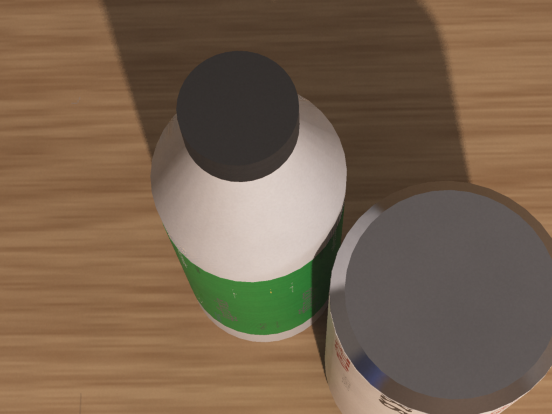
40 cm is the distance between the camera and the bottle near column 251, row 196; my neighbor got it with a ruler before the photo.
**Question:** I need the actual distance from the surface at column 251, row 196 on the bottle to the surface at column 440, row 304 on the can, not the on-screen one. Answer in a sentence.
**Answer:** It comes to 7.9 cm.

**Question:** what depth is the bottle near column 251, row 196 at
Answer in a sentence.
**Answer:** The stated value is 40 cm.

